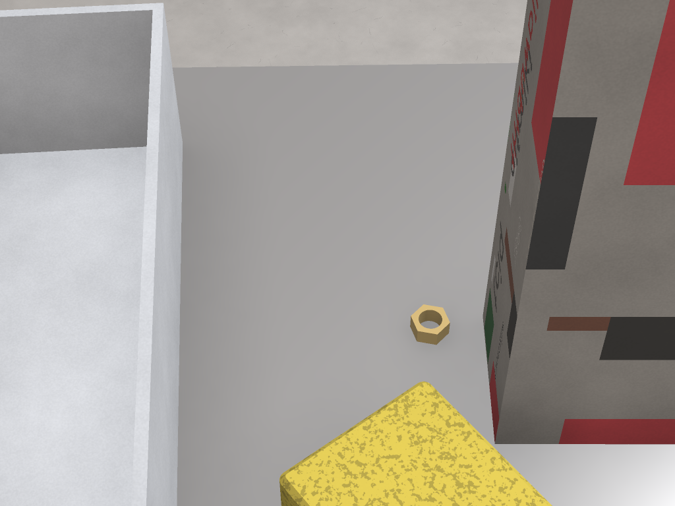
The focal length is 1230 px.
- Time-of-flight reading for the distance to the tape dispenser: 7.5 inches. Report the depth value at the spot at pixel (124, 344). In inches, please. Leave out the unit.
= 18
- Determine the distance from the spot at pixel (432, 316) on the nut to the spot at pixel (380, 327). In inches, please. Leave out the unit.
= 0.8
